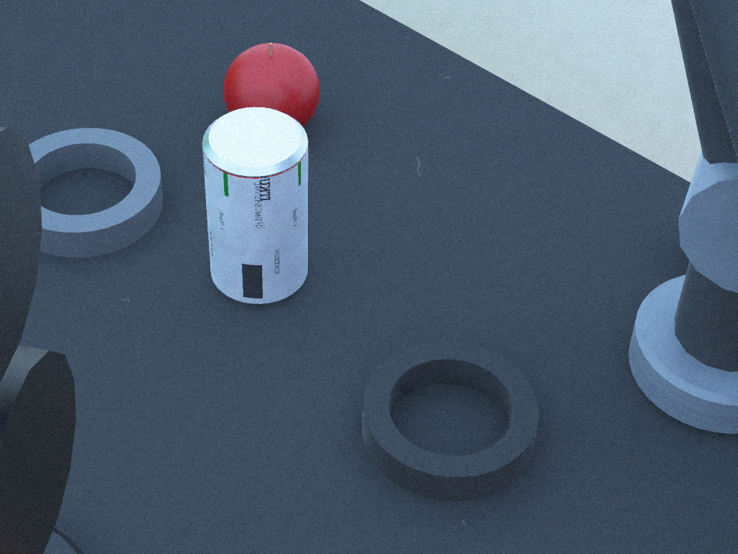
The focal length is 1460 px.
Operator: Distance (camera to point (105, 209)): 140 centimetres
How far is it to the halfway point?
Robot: 70 centimetres.
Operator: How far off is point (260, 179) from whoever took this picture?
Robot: 120.4 centimetres.
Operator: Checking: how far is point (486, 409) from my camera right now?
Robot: 124.1 centimetres.
